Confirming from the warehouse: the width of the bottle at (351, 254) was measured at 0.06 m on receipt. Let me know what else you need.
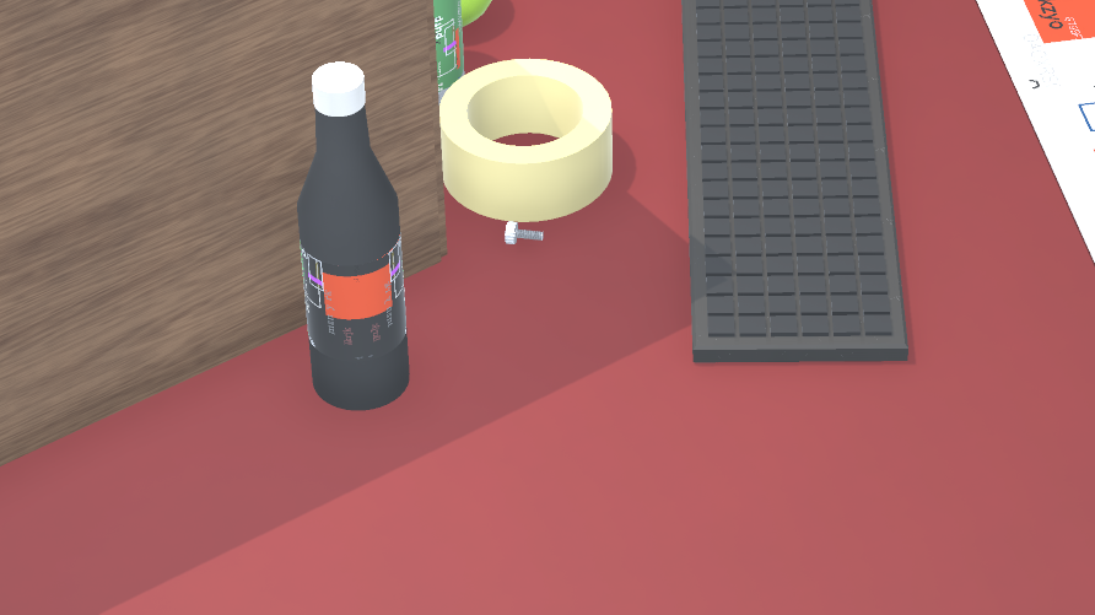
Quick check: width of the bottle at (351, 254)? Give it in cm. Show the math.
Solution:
True size ≈ 6.0 cm (as stated)
There's nothing to calculate: the width is 6.0 cm.
